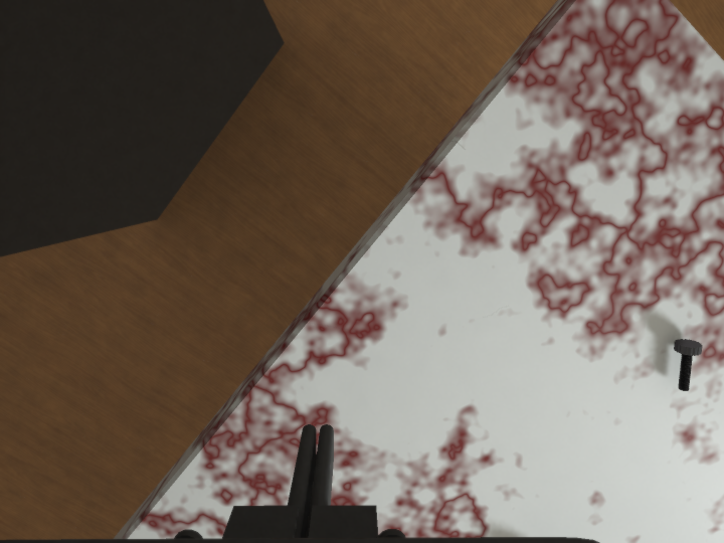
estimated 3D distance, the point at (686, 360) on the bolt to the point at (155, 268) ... 112.1 centimetres
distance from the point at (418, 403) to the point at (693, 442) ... 13.4 centimetres
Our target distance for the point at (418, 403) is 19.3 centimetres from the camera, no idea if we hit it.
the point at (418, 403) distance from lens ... 18.9 centimetres
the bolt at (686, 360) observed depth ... 18.1 centimetres
